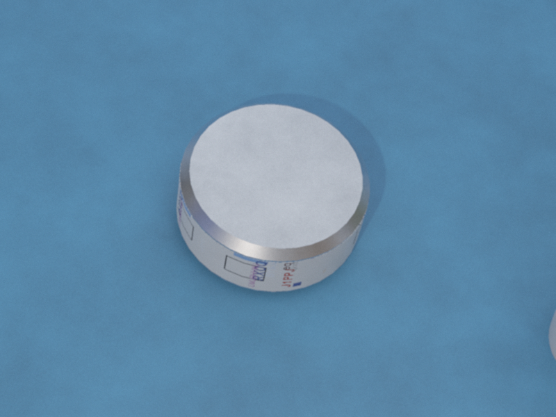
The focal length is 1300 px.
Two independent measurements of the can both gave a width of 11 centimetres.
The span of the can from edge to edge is 11 centimetres.
